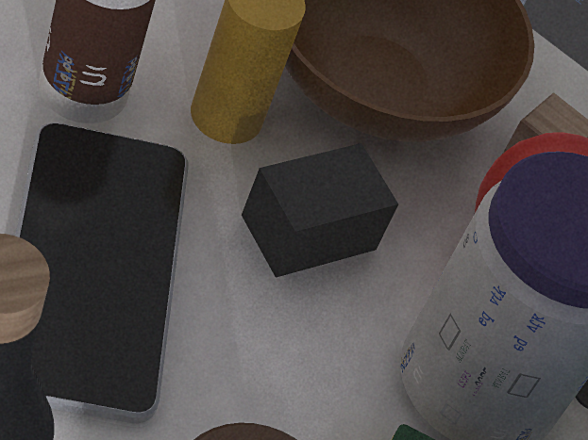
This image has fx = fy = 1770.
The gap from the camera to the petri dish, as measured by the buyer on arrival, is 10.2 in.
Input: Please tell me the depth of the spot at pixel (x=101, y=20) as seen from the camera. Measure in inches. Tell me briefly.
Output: 32.7 in or so.
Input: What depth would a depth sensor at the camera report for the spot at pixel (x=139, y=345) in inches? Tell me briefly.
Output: I'd say 31.8 in.
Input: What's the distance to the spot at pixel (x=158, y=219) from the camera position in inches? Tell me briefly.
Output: 33.6 in from the camera.
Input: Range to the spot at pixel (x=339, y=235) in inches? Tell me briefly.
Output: Around 33.7 in.
